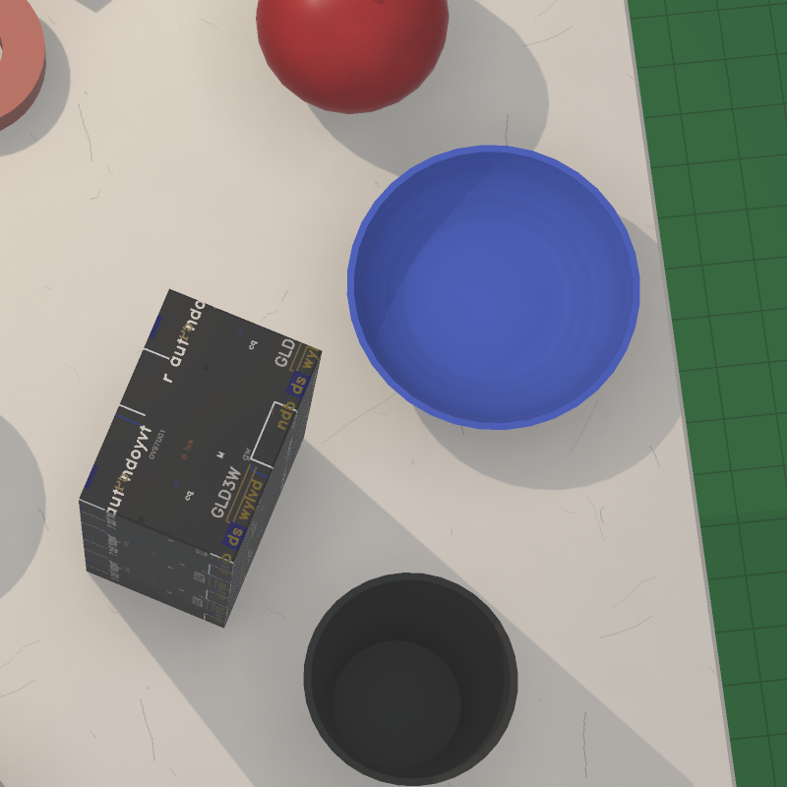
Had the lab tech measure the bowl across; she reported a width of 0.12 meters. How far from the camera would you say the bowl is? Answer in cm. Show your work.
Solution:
True span ≈ 12.0 cm (your figure)
Edge pixels: (347, 287), (639, 287)
Apparent span = 639 - 347 = 292 px
Focal length ≈ 3550 px
Distance from the camera = focal length × true span / apparent span = 3550 × 12.0 / 292 = 145.9 cm
